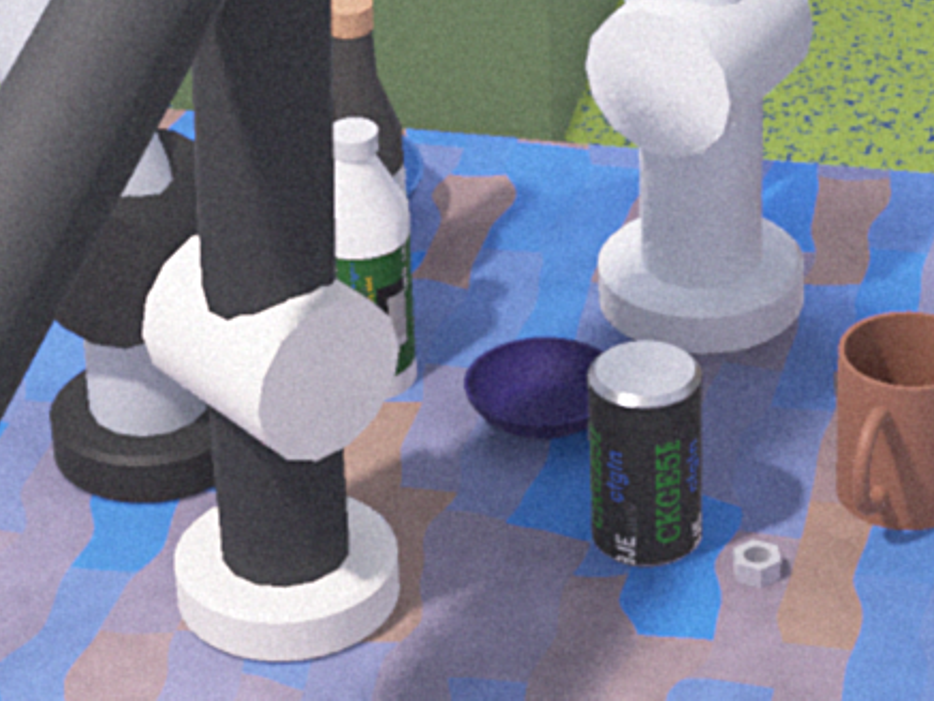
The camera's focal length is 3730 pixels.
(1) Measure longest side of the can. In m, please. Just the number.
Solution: 0.13
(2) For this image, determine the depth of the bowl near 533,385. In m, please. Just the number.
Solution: 2.36
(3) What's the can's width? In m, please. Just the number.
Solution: 0.06
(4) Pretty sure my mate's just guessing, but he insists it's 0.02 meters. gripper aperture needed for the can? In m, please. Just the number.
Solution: 0.06
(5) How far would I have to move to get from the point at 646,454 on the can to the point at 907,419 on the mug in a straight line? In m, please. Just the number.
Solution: 0.16
